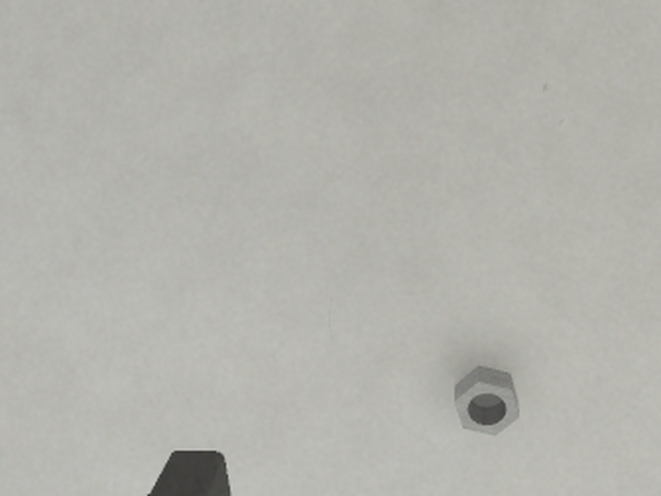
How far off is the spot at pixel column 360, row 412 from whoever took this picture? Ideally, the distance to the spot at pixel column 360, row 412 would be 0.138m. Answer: 0.165m.
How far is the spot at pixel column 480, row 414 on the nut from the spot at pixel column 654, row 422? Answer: 0.04m.
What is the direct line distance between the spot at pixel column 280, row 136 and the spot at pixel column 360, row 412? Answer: 0.066m.
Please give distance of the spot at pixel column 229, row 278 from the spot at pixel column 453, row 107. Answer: 0.06m.
